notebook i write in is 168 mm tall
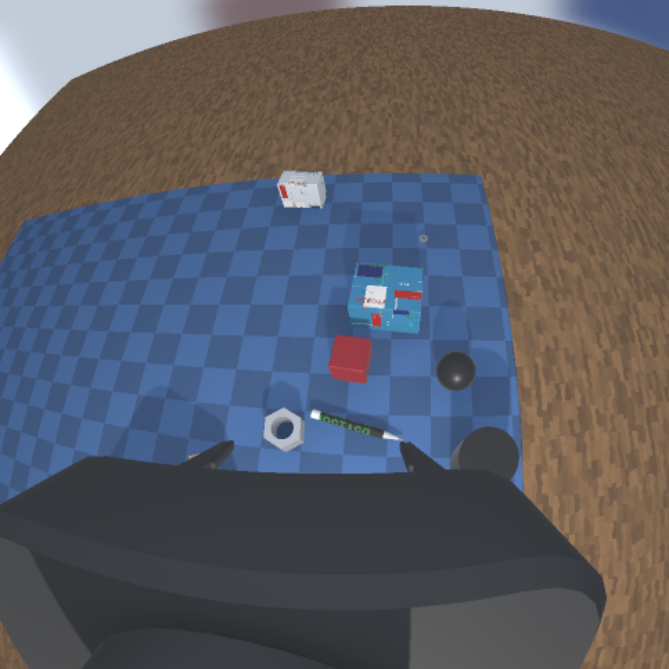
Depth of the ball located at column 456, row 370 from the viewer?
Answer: Approximately 368 mm.
